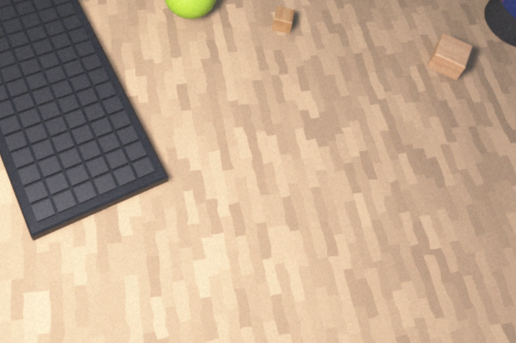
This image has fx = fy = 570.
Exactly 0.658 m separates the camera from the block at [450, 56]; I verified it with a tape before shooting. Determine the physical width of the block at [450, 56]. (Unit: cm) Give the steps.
Depth = 65.8 cm (given)
Opposite edges: (433, 49), (466, 63)
Span in pixels = √((466 − 433)² + (63 − 49)²) = 36 px
Physical span = depth × span in pixels ÷ focal length = 65.8 × 36 ÷ 570 = 4.2 cm
